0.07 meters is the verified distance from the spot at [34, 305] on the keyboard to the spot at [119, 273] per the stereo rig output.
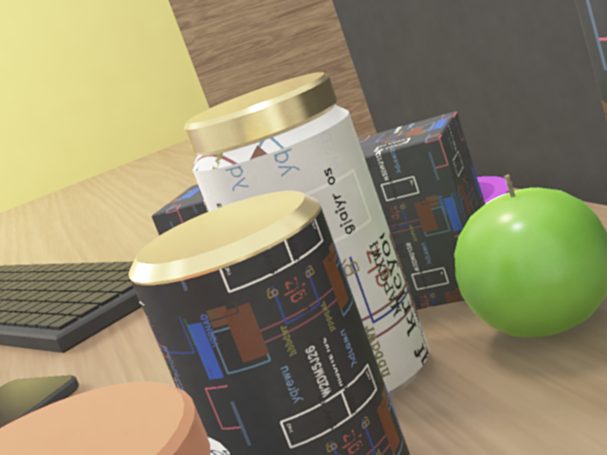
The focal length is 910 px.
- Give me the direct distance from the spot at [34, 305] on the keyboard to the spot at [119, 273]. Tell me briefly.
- 0.07 meters
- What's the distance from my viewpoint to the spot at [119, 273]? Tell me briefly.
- 0.73 meters.
